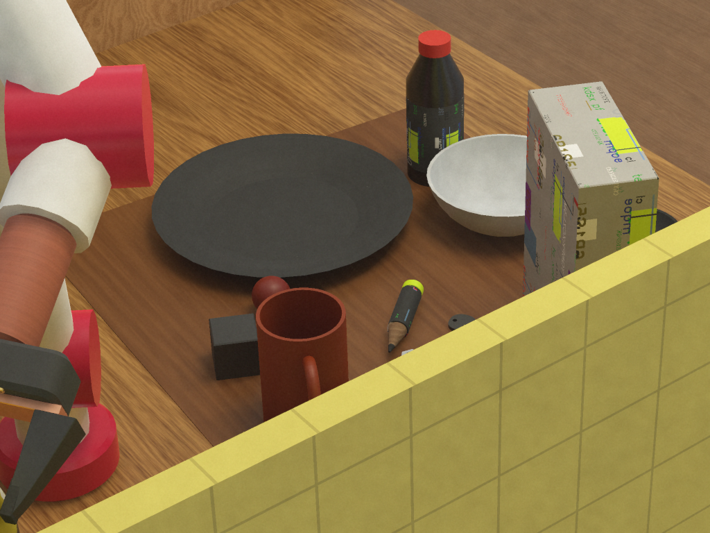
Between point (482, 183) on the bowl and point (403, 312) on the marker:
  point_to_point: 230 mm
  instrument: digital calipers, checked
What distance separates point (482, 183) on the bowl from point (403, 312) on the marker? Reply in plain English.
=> Based on your figure, 230 mm.
